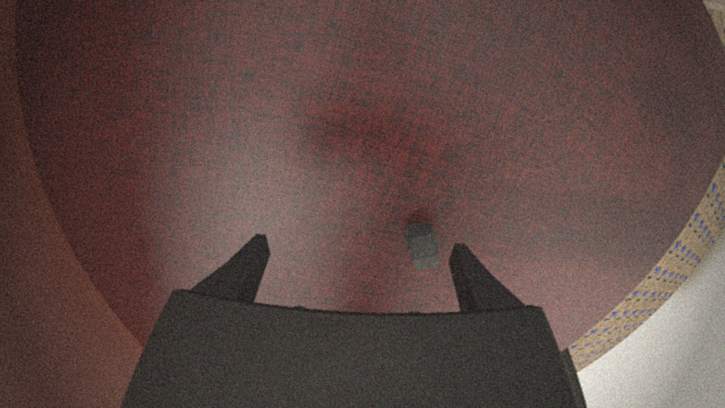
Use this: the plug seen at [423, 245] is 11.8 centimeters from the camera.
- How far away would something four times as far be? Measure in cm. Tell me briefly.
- That comes to 47.2 centimeters.
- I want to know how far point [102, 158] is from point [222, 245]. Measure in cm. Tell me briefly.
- As the crow flies, point [102, 158] to point [222, 245] is 10.1 centimeters.
